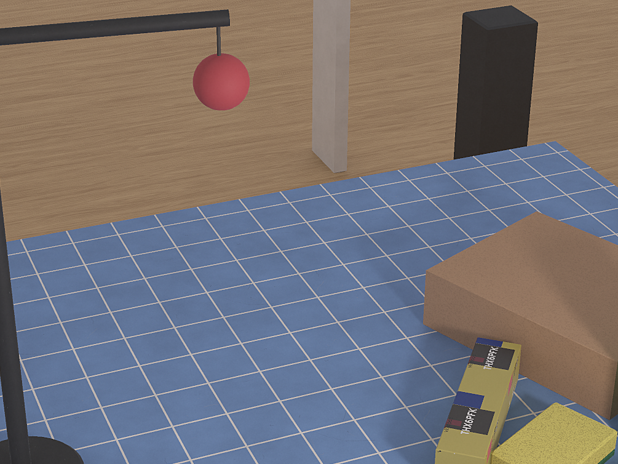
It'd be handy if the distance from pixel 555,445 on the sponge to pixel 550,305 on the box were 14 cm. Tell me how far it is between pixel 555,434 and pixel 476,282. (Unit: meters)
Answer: 0.2 m
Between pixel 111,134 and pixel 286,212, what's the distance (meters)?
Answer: 2.17 m
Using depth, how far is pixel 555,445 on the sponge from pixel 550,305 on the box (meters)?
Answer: 0.17 m
